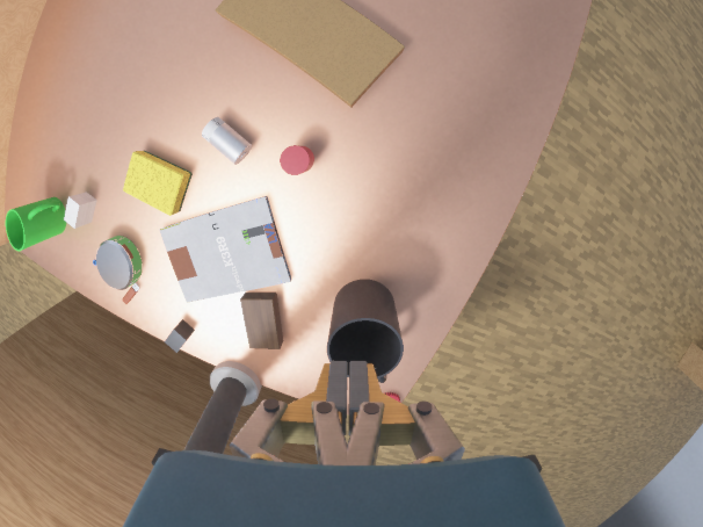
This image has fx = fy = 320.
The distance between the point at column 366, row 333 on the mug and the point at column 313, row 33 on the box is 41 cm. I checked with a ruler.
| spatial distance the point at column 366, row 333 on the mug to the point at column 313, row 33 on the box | 41 cm |
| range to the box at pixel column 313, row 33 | 31 cm |
